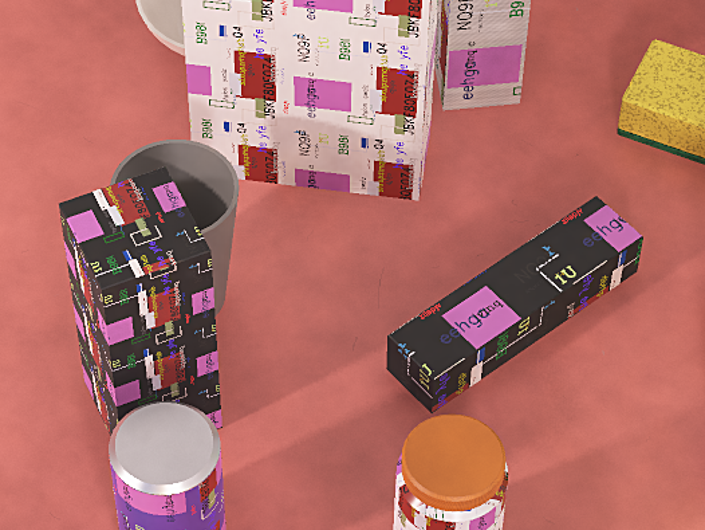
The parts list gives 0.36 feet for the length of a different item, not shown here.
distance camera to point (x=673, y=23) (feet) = 5.7
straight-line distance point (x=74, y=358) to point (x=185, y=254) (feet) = 0.7
